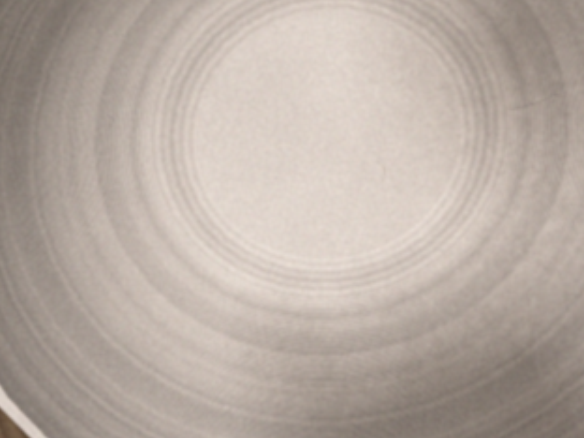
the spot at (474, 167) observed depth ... 228 millimeters
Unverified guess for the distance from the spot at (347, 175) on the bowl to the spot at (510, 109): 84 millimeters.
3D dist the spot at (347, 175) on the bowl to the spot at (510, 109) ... 44 millimeters
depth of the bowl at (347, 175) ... 229 millimeters
